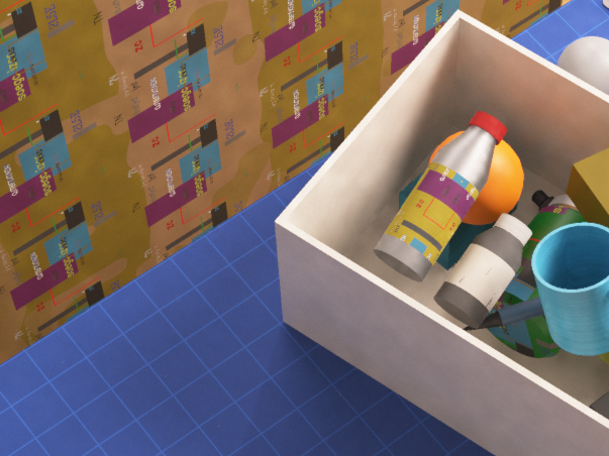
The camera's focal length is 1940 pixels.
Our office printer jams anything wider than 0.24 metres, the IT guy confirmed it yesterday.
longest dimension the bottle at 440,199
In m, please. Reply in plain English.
Around 0.15 metres, longest side.
